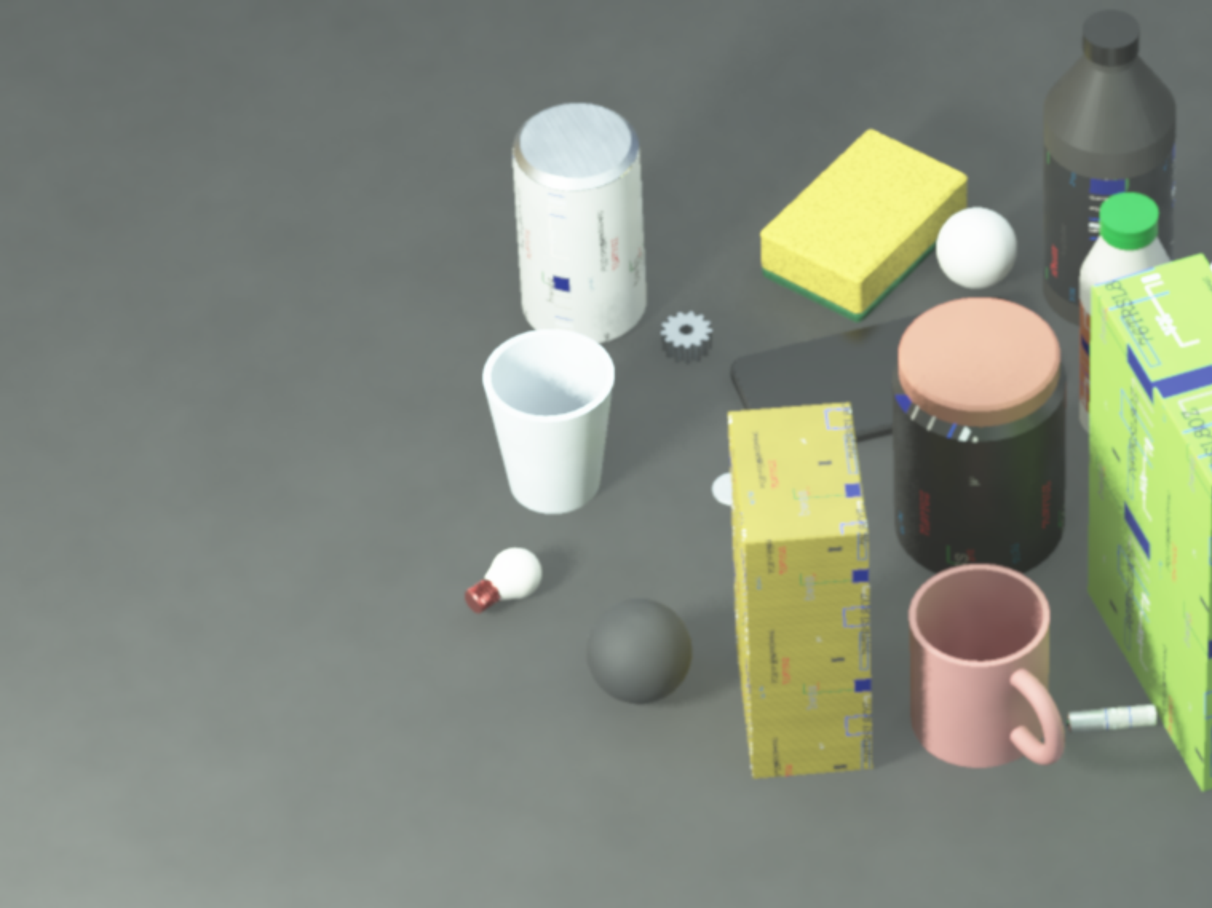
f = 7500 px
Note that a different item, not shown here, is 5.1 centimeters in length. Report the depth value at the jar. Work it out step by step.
Real size ≈ 13.7 cm
Edge pixels: (979, 299), (979, 564)
Apparent size = 564 - 299 = 265 px
Distance = focal length × real size / apparent size = 7500 × 13.7 / 265 = 387.7 cm
